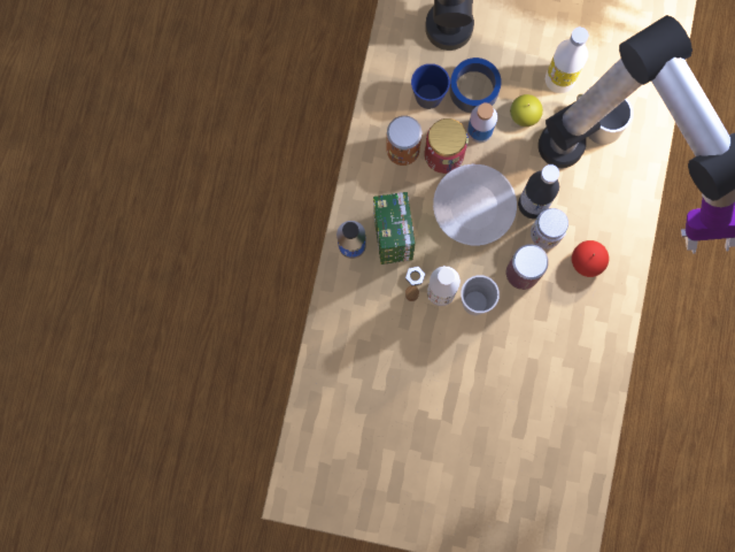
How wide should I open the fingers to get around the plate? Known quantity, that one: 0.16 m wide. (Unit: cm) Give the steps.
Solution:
Actual span = 16.0 cm (from the question)
So the width is 16.0 cm.
